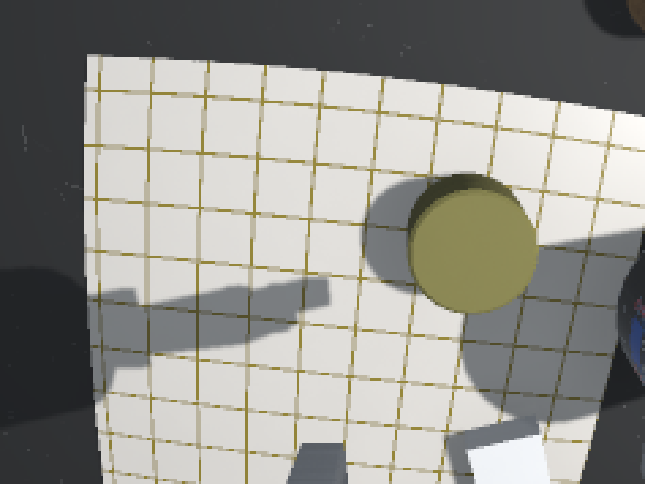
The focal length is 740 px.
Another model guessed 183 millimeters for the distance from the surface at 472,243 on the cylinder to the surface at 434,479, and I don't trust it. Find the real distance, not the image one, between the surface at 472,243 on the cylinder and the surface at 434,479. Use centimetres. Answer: Roughly 12.3 centimeters.
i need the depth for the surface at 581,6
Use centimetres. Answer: Approximately 24.8 centimeters.
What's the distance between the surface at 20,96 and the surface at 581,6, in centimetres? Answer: Around 21.8 centimeters.
